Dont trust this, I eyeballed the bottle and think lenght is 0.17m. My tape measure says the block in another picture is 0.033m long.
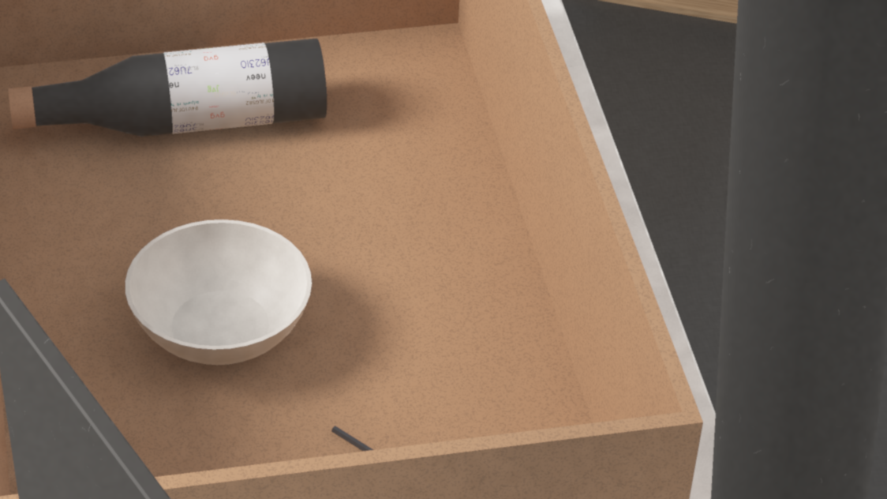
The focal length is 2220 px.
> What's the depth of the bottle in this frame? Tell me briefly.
The camera sees the bottle at a depth of 1.62m.
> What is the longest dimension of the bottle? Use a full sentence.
The true length of the bottle, not its pixel size, is 0.23m.
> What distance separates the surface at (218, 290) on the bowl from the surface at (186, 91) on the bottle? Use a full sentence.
Taking depth into account, the surface at (218, 290) on the bowl and the surface at (186, 91) on the bottle are 0.17m apart.
